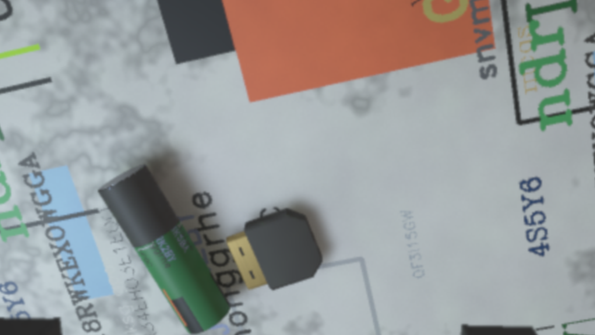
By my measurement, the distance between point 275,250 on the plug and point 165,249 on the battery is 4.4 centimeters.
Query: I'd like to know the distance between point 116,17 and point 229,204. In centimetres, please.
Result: 8.5 centimeters
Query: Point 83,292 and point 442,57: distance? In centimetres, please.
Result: I get 18.2 centimeters.
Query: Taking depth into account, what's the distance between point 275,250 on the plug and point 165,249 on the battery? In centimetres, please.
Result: I get 4.4 centimeters.
